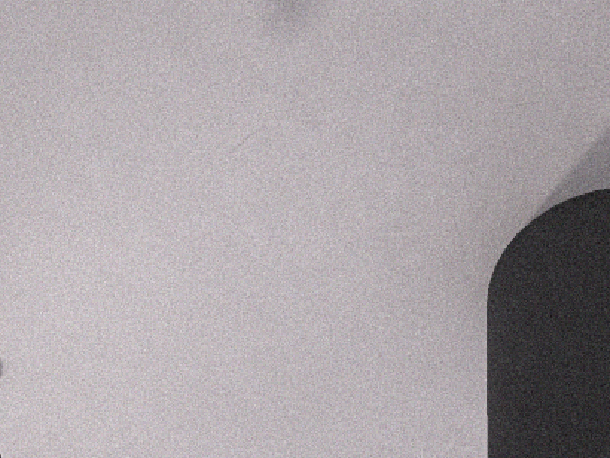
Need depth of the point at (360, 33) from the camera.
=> ~16 cm
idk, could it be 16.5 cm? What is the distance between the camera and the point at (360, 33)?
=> ~16 cm
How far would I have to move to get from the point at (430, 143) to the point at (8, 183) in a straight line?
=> ~10.2 cm
